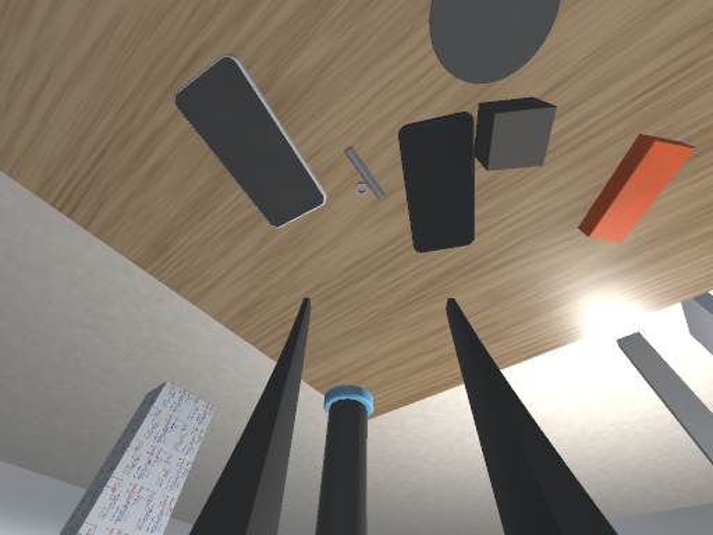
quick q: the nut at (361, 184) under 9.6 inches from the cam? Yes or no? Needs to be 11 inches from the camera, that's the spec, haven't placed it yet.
No

